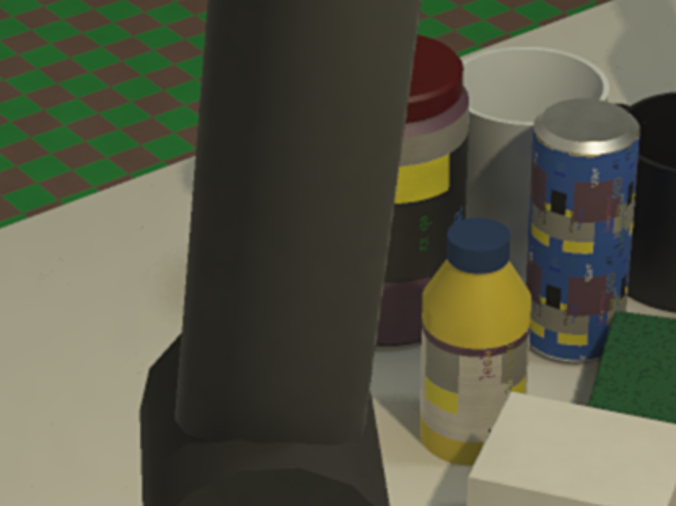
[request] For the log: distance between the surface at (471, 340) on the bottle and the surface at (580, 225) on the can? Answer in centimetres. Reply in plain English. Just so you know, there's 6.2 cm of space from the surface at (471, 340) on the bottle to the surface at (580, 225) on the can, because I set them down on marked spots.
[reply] A string stretched from the surface at (471, 340) on the bottle to the surface at (580, 225) on the can would measure 6.2 cm.
